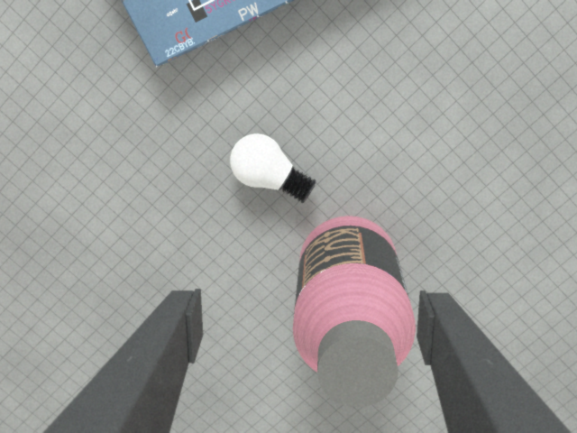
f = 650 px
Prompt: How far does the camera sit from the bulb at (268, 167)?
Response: 0.303 m

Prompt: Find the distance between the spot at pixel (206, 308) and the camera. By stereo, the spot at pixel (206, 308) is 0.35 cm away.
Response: About 0.355 m, going by the photo. Is 0.35 cm a typo?

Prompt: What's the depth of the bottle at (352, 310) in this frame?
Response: 0.251 m

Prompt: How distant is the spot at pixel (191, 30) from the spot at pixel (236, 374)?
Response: 0.19 m

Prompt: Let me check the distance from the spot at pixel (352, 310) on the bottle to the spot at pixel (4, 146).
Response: 0.201 m

